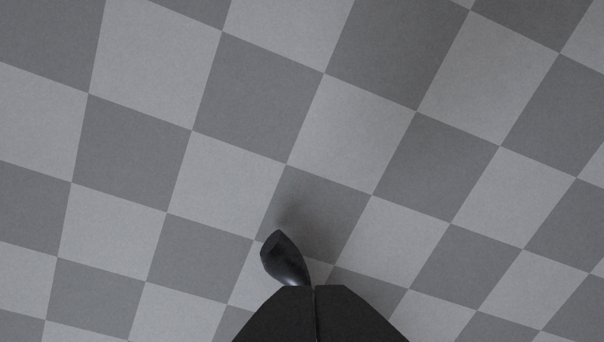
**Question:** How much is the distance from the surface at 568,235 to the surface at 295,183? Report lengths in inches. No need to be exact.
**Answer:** 4 in

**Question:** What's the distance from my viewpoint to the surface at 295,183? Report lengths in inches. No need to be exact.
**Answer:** 5 in

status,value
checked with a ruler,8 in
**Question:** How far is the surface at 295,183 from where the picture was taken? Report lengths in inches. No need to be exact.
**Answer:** 8 in

